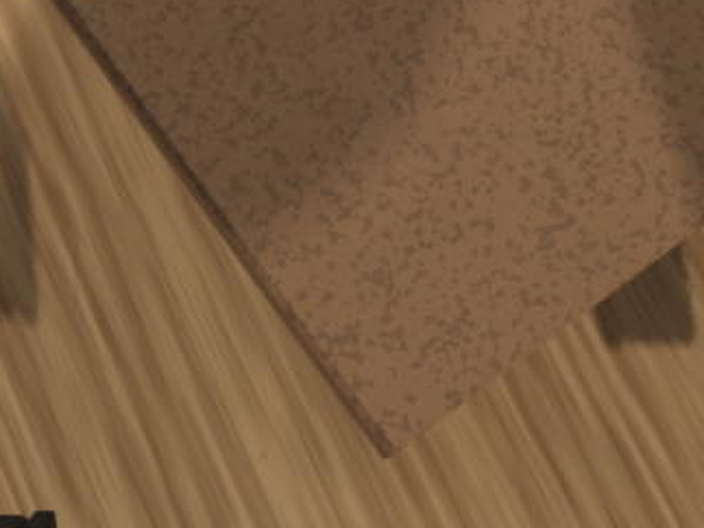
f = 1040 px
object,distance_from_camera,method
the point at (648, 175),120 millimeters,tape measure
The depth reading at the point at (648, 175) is 120 millimeters.
